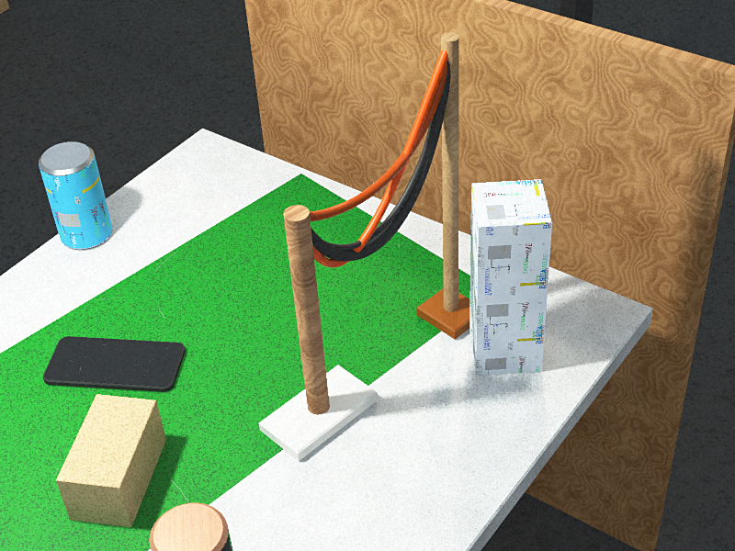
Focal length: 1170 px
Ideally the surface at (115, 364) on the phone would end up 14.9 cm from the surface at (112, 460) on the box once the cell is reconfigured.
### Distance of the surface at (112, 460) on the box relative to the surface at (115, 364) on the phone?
About 19.3 cm, straight-line.

